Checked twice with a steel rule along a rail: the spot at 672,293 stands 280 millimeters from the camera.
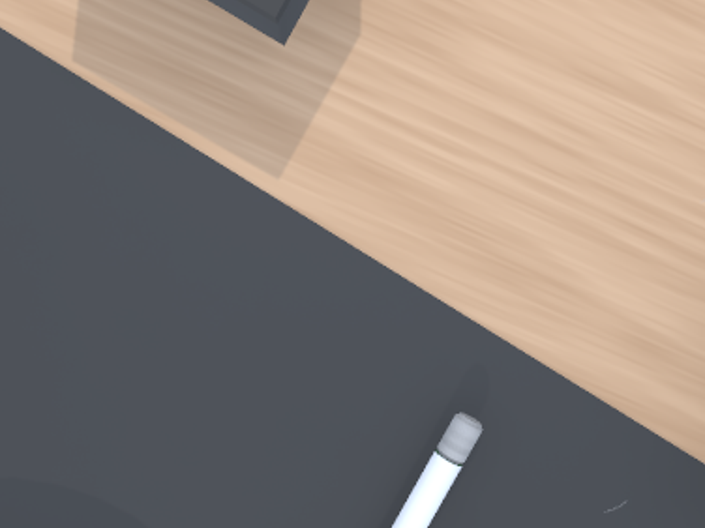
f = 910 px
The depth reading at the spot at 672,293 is 280 millimeters.
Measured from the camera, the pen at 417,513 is 274 millimeters away.
